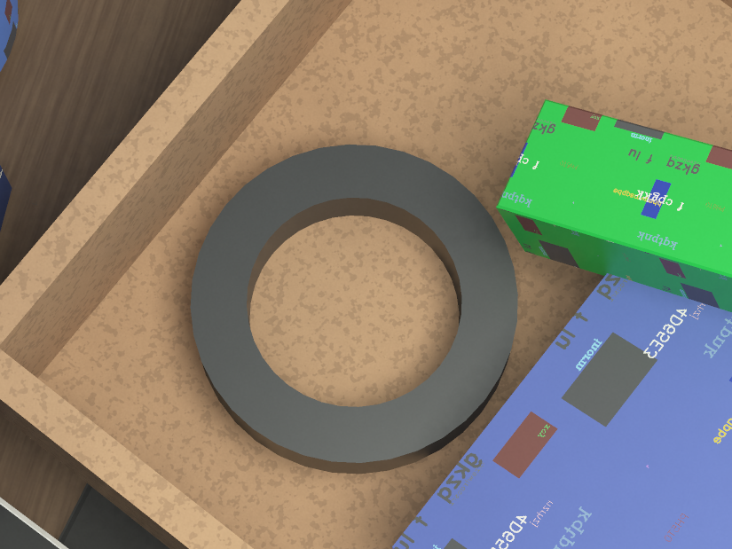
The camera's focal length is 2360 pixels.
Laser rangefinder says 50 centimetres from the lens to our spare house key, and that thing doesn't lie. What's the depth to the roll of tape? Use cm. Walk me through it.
Real span: about 11.5 cm
Opposite edges: (200, 356), (511, 260)
Apparent span = sqrt((511 - 200)^2 + (356 - 260)^2) = 325 px
Depth = focal length * real span / apparent span = 2360 * 11.5 / 325 = 83.5 cm
